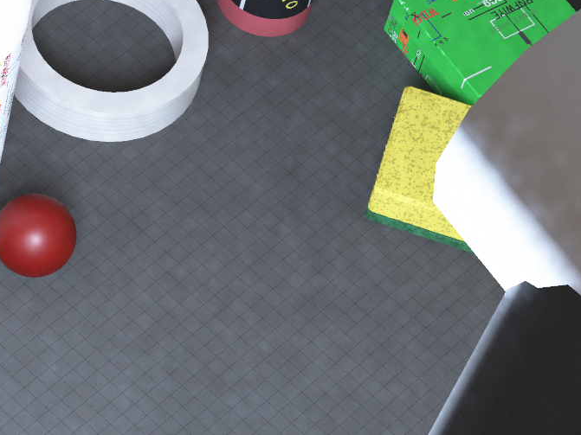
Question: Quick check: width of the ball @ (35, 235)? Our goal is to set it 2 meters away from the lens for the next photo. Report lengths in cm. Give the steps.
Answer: Depth ≈ 159.1 cm
Edge pixels: (4, 206), (63, 264)
Size in pixels = √((63 - 4)² + (264 - 206)²) = 83 px
Focal length ≈ 3380 px
Actual size = depth × size in pixels / focal length = 159.1 × 83 / 3380 = 3.9 cm
